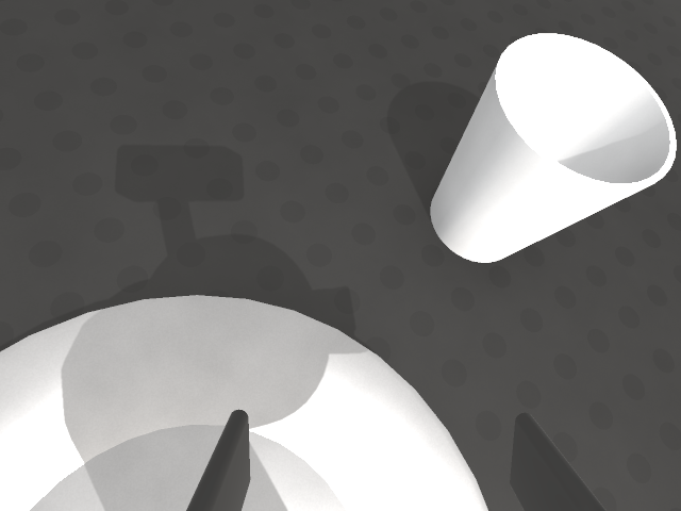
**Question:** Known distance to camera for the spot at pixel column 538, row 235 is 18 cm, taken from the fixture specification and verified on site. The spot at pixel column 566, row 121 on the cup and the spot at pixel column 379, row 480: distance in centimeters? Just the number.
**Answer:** 16.4

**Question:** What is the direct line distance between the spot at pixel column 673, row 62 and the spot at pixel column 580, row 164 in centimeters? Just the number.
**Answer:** 21.1

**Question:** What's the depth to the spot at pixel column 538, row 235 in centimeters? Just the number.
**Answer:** 18

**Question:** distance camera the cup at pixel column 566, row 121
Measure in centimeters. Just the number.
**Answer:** 19.1

